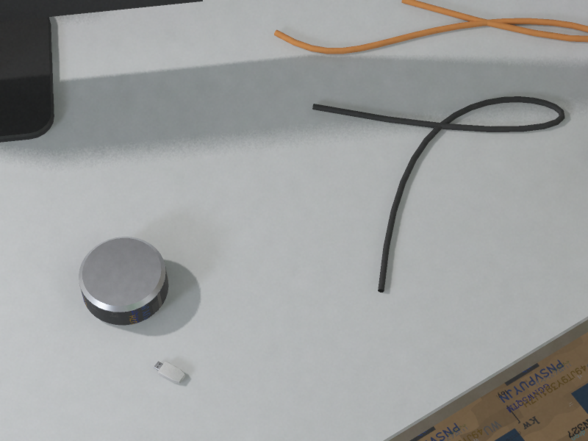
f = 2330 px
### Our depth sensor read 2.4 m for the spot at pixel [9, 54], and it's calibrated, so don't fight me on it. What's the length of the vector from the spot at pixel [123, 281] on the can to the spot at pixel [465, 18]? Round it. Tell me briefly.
I get 0.5 m.

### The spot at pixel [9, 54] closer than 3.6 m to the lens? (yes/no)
yes

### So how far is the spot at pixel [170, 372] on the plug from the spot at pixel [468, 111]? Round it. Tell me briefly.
Straight line: 0.4 m.

